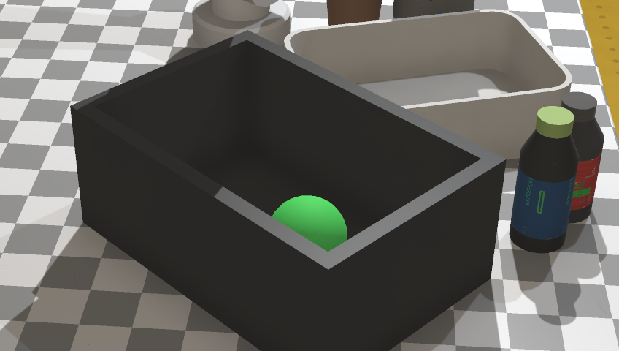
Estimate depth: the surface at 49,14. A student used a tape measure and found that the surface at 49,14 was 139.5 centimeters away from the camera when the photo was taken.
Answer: 139.5 centimeters
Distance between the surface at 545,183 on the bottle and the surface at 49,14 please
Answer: 66.9 centimeters
